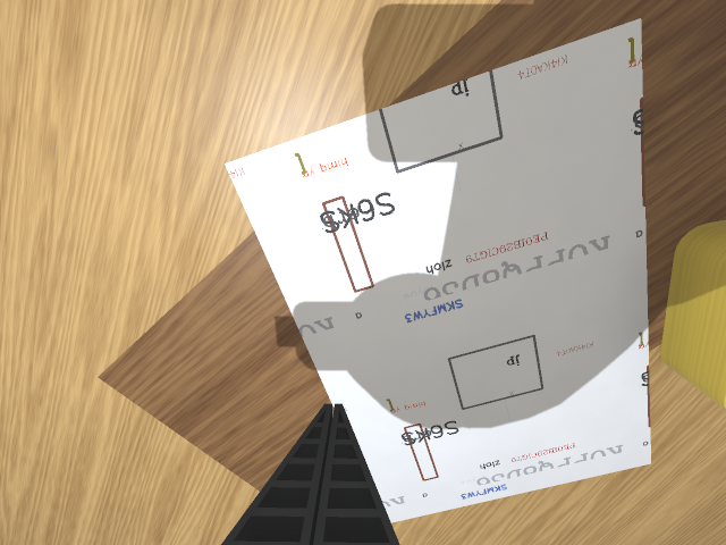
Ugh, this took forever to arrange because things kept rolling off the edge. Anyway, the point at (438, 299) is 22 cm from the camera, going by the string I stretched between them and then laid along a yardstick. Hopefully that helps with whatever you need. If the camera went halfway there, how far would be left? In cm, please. 11 cm
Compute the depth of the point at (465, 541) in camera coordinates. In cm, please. ~30.7 cm
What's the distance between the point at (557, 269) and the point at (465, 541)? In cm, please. ~25.2 cm
